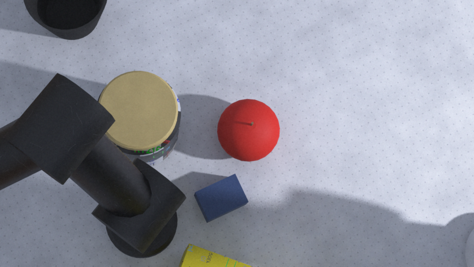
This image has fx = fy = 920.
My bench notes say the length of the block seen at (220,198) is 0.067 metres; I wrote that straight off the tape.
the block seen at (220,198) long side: 0.067 metres.
